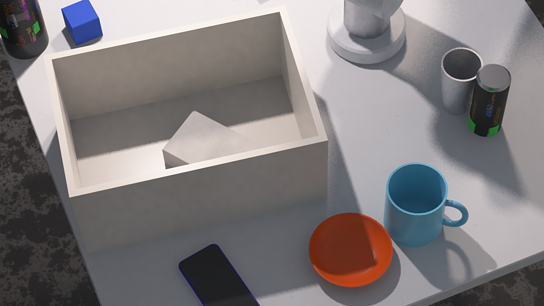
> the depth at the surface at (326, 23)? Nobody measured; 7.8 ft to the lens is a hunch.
Around 7.2 ft
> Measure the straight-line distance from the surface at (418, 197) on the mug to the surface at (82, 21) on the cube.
Around 2.1 ft
